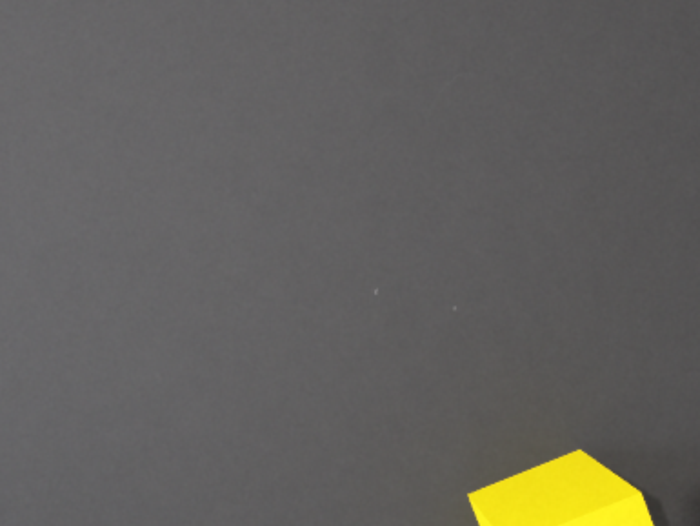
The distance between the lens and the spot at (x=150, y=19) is 26 cm.
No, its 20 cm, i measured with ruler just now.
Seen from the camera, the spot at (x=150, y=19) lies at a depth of 20 cm.
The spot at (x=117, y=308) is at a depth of 20 cm.
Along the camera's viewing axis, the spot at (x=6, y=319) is 20 cm out.
